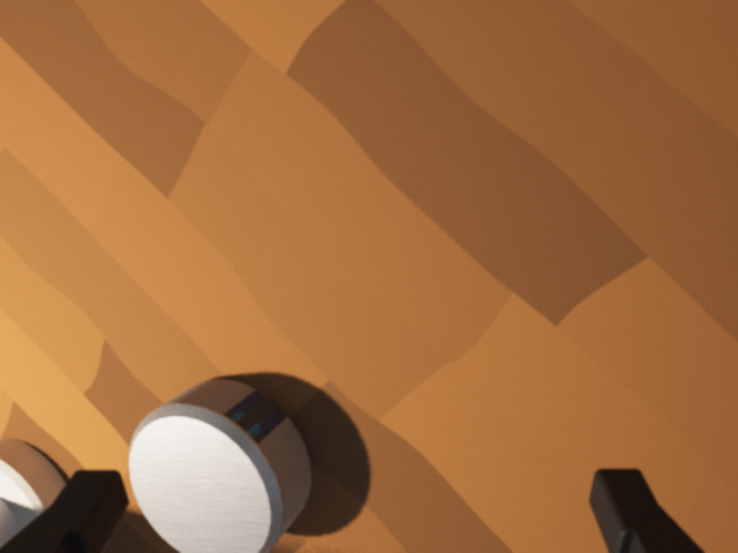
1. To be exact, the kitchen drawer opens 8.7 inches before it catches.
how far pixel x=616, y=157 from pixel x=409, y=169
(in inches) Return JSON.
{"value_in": 3}
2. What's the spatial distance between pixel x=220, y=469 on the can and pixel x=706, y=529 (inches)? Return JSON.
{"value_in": 7.9}
